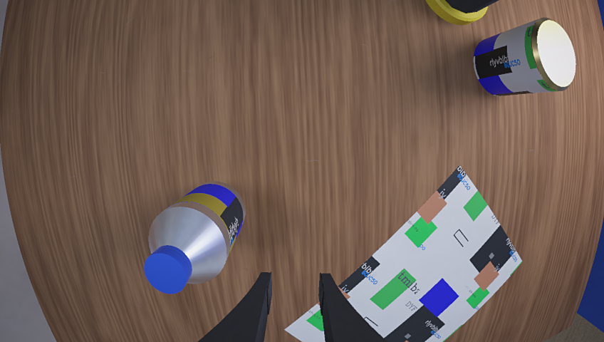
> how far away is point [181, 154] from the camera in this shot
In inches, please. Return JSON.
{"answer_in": 11.6}
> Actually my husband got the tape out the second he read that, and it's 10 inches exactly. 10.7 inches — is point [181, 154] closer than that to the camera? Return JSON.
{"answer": true}
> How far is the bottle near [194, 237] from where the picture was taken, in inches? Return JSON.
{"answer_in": 6.4}
